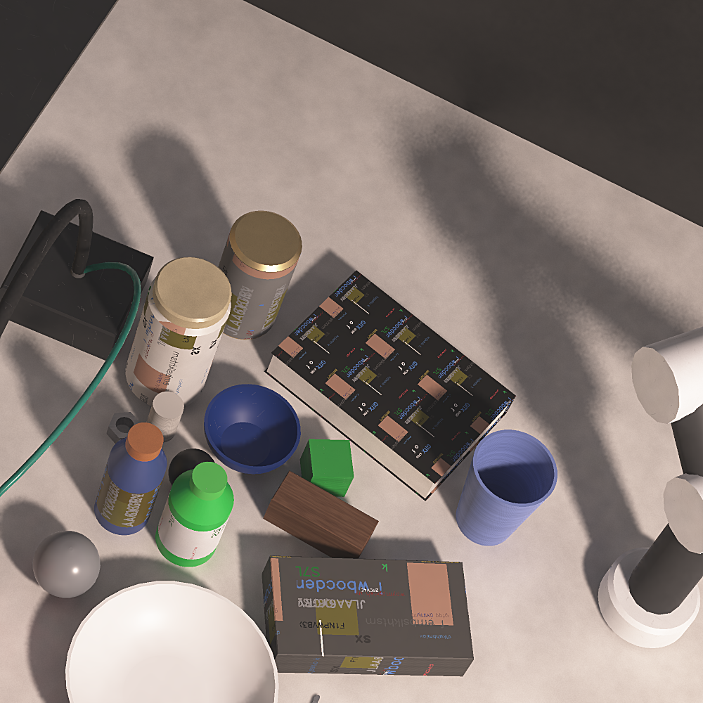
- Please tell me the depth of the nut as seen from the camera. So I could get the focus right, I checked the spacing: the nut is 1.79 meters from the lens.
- 1.79 meters
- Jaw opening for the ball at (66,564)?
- 0.05 meters
